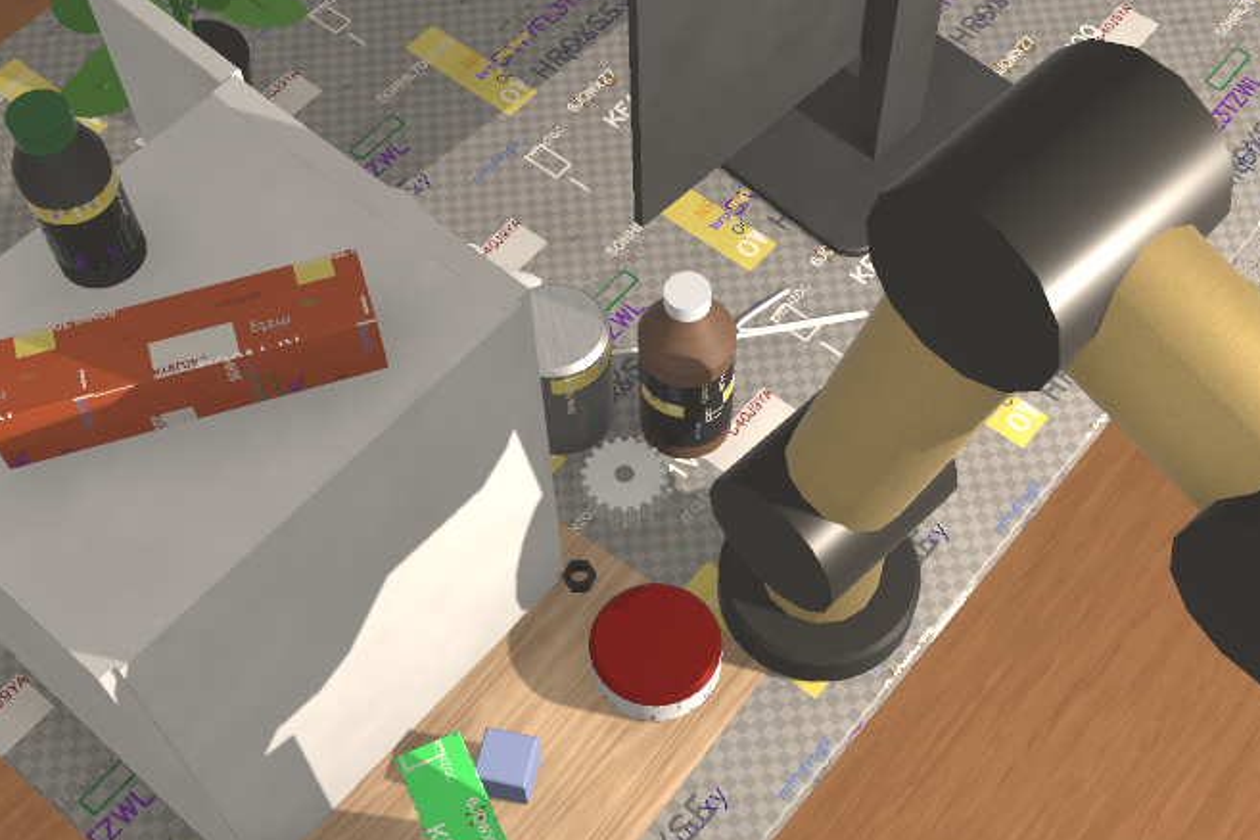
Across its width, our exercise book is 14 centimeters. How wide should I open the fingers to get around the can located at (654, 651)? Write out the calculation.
Depth ≈ 108.0 cm
Edges: (589, 652), (720, 652)
Span in the image = 720 − 589 = 131 px
Focal length ≈ 1710 px
True span = depth × span in the image / focal length = 108.0 × 131 / 1710 = 8.3 cm
